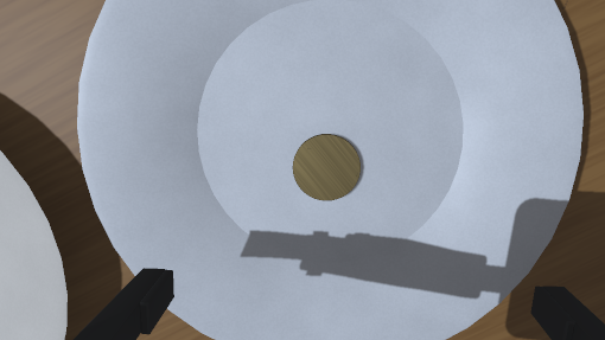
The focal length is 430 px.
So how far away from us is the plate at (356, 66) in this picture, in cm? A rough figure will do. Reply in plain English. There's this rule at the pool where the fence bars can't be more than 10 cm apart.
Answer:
Approximately 15 cm.
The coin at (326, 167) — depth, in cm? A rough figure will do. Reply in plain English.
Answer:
Looks like 15 cm.
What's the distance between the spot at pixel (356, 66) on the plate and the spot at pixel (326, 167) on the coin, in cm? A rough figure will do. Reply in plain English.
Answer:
Roughly 4 cm.
